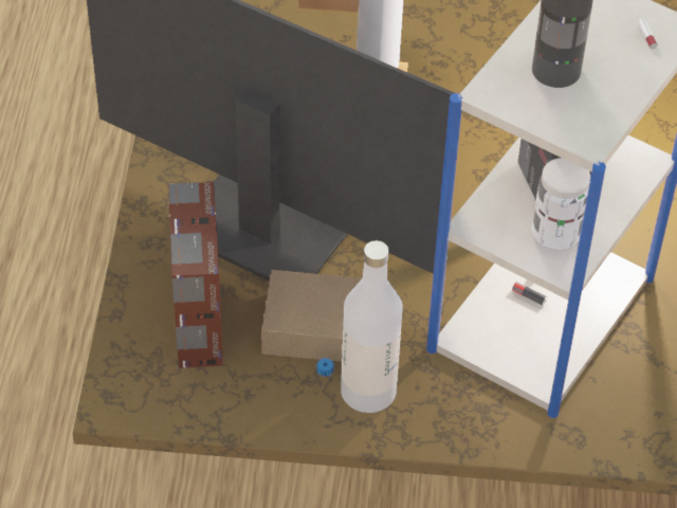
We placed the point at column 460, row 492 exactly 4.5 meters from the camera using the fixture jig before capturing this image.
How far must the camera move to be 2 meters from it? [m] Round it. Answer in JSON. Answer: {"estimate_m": 2.5}
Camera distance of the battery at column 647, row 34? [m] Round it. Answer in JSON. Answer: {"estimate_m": 2.9}
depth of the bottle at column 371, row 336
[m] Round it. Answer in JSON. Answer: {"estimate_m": 3.1}
